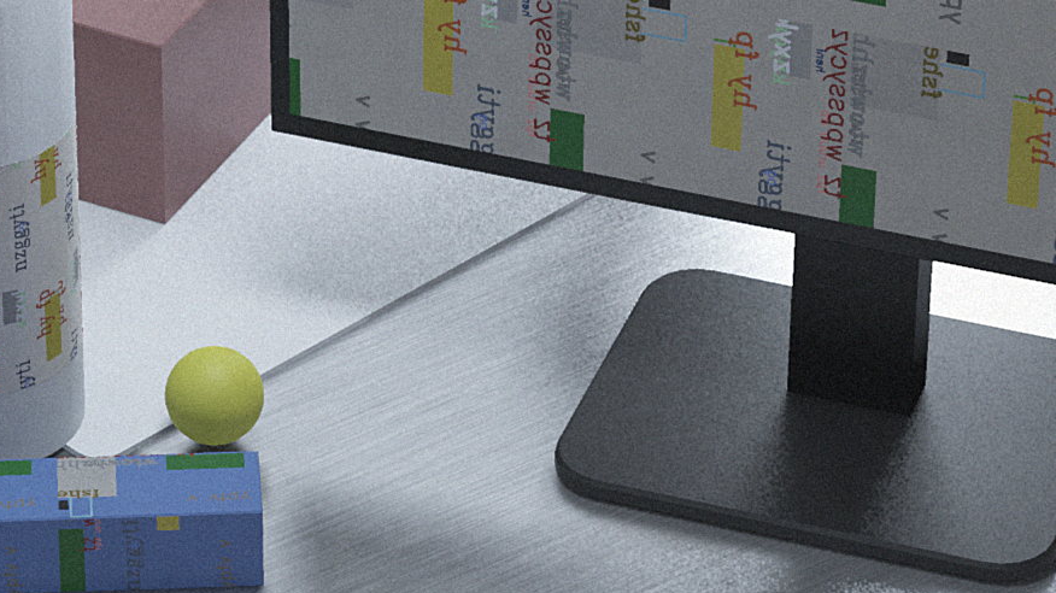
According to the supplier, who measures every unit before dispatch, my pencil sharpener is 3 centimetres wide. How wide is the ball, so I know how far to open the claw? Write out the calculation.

Distance ≈ 277.1 cm
Edges: (165, 395), (263, 395)
Apparent span = 263 - 165 = 98 px
Focal length ≈ 6500 px
True span = distance * apparent span / focal length = 277.1 * 98 / 6500 = 4.2 cm
